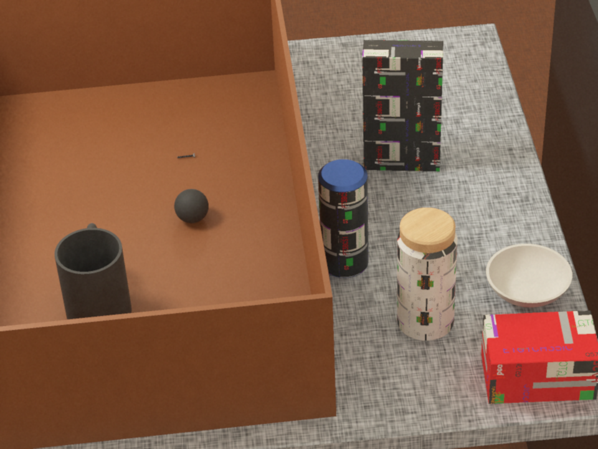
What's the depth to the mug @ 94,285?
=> The mug @ 94,285 sits about 161 cm away.
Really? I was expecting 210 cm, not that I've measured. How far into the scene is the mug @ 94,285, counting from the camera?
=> Maybe 161 cm.
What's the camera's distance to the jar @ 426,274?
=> About 156 cm from the camera.
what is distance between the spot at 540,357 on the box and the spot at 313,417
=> I get 24 cm.
